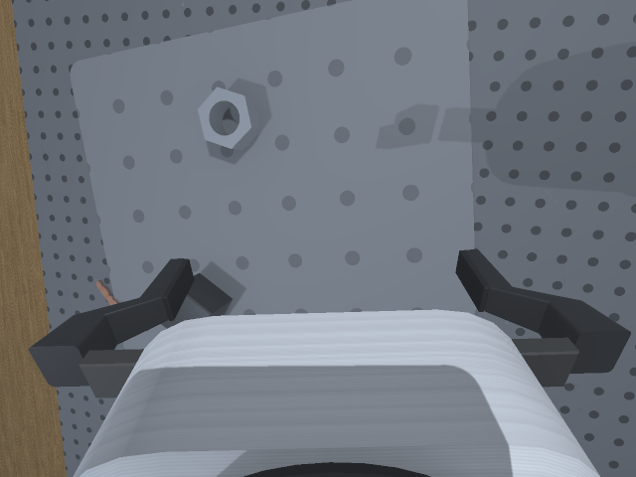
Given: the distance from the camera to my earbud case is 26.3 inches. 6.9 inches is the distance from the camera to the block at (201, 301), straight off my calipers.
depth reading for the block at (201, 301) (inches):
6.9
